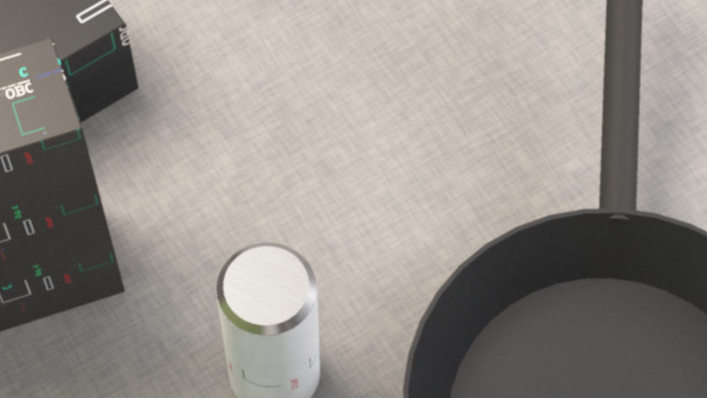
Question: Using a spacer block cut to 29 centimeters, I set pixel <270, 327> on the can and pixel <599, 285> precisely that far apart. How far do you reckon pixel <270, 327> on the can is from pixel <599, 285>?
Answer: 29 centimeters

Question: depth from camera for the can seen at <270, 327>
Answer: 123.1 centimeters

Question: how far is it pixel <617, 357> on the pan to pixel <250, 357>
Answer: 27.5 centimeters

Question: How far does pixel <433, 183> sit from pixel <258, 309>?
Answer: 25.9 centimeters

